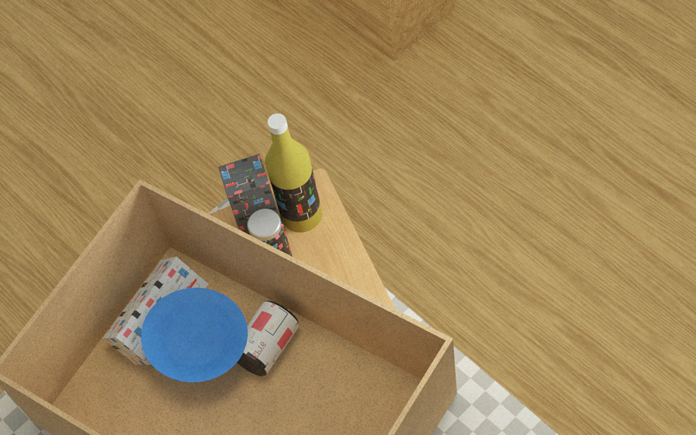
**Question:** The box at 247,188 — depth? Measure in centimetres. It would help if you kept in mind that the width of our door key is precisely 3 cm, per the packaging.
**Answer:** 209 cm

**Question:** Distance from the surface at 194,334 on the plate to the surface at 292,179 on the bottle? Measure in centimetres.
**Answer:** 31 cm

